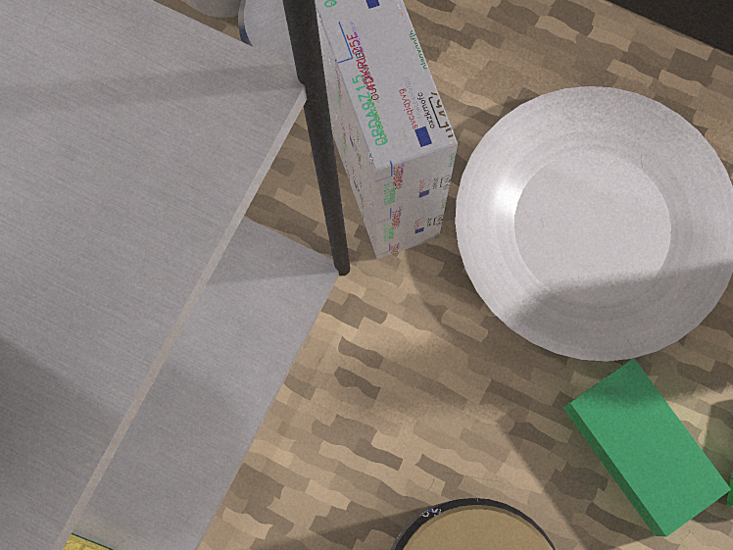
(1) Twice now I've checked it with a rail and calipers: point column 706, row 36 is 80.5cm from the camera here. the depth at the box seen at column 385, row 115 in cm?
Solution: 38.8
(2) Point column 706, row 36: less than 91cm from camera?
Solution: Yep.
